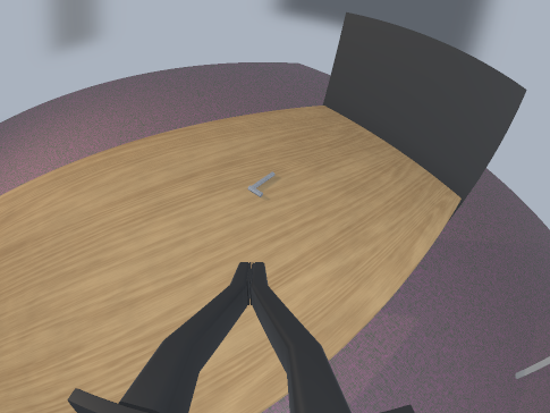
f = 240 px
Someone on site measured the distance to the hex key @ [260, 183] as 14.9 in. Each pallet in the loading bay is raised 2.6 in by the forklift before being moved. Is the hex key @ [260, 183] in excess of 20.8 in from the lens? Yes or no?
No.
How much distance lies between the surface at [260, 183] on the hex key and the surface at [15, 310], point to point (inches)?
15.8 in.
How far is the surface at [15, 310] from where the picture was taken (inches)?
6 in.
